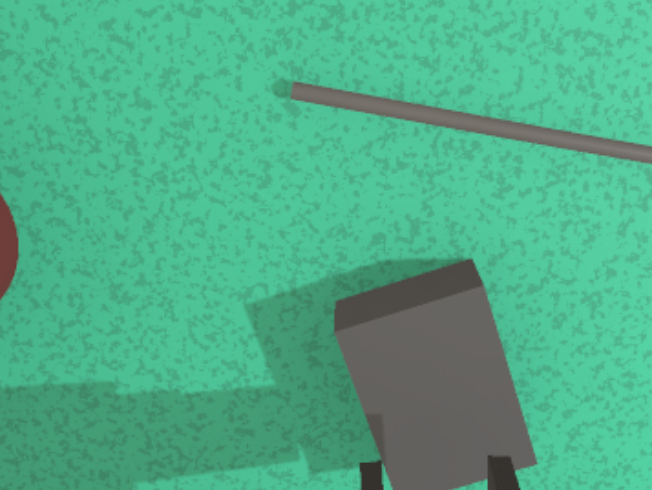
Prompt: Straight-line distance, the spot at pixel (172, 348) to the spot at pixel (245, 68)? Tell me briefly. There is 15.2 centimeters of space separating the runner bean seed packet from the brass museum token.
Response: Approximately 7.3 centimeters.

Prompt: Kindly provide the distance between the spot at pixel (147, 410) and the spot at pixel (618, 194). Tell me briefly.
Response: 13.1 centimeters or so.

